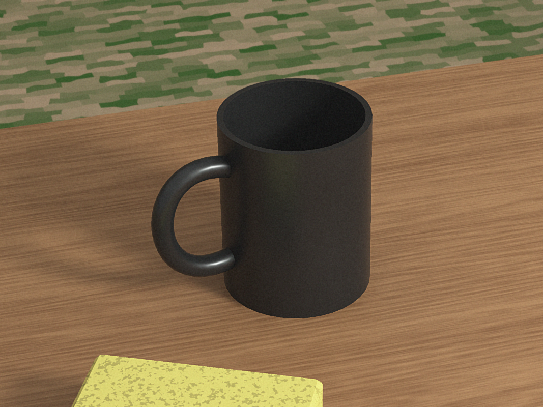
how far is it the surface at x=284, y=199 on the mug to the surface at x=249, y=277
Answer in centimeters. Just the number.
4.9
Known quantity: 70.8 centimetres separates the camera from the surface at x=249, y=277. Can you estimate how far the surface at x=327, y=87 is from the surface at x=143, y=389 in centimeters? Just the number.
17.5
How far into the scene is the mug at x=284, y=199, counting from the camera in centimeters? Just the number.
67.7
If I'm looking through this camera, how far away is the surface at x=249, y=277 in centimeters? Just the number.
70.8
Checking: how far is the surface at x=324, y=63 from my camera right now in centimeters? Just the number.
264.4
